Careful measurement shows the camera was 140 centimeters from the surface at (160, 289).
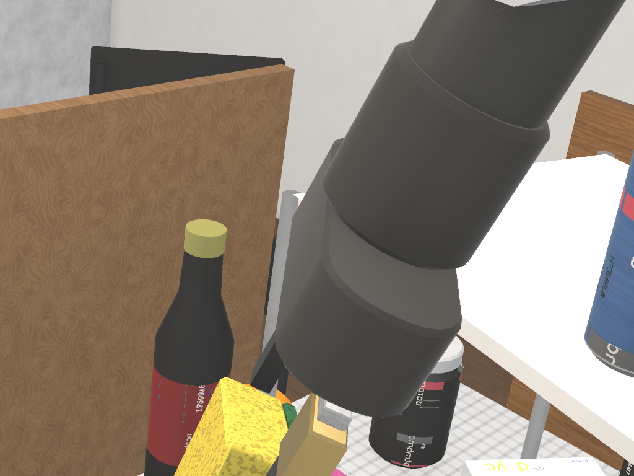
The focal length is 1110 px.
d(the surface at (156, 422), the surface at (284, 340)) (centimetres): 63.2
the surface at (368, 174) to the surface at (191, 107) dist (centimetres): 91.1
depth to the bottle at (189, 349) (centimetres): 98.9
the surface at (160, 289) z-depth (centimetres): 140
